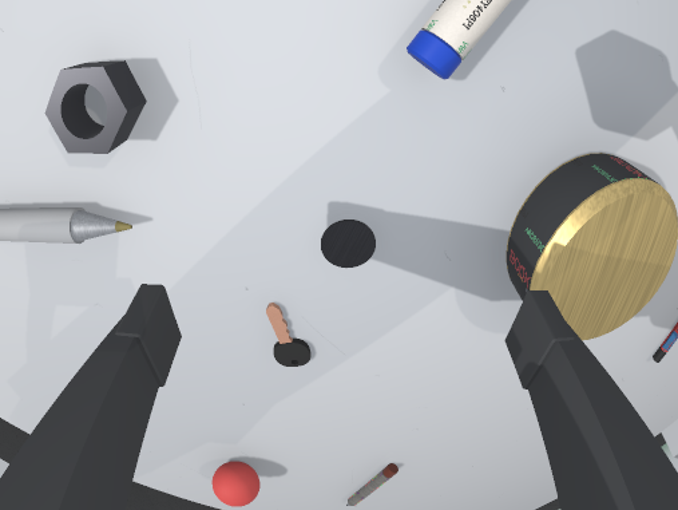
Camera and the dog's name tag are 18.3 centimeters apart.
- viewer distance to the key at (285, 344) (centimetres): 18.8
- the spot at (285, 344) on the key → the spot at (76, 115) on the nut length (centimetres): 14.4
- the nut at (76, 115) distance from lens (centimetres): 11.3
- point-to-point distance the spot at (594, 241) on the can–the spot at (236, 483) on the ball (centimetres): 28
